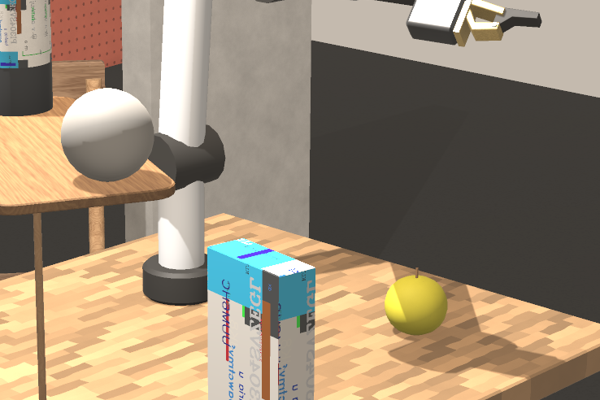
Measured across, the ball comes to 6 cm.
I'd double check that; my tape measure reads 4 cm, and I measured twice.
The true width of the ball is 4 cm.
